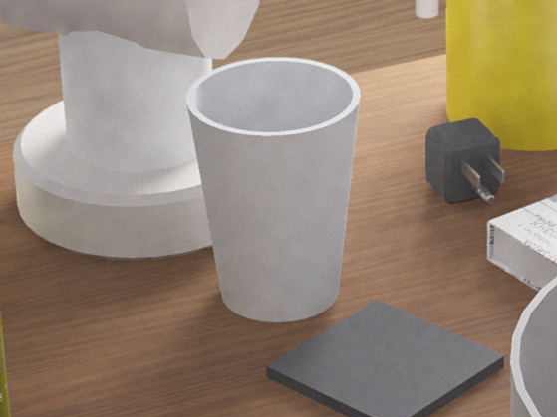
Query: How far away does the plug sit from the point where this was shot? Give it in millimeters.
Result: 1228
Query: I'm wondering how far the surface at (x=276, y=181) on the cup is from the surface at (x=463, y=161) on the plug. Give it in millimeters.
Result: 149
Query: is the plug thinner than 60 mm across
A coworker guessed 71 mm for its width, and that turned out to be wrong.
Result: yes
